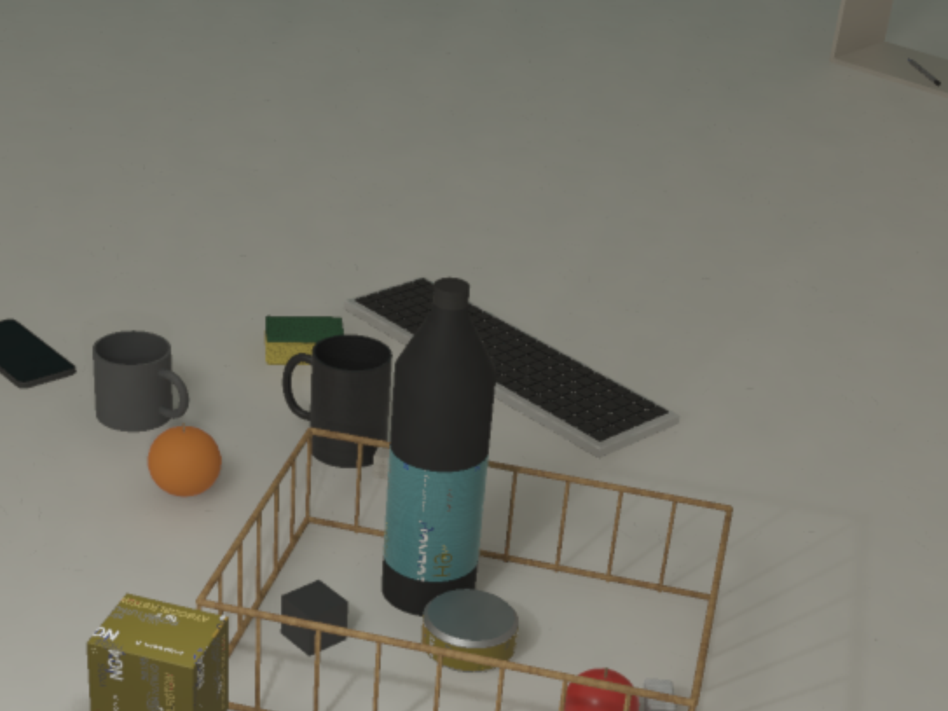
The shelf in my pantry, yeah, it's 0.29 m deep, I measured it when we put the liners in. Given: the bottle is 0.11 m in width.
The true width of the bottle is 0.11 m.
